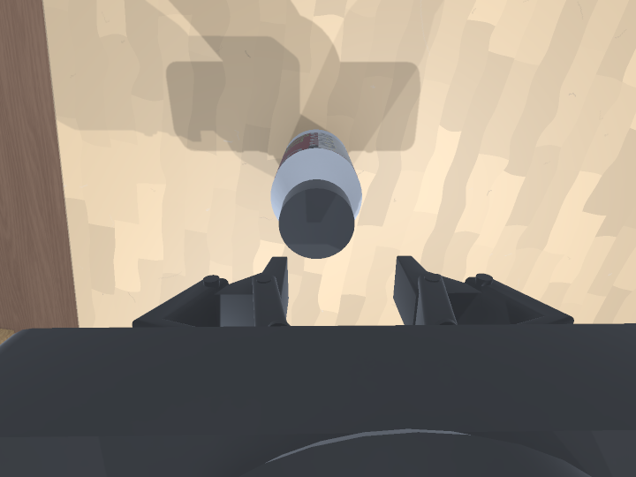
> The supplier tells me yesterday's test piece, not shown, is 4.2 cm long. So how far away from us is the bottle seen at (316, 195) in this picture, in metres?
0.139 metres
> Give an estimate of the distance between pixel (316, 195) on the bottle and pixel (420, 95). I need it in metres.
0.132 metres
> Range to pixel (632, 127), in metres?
0.236 metres
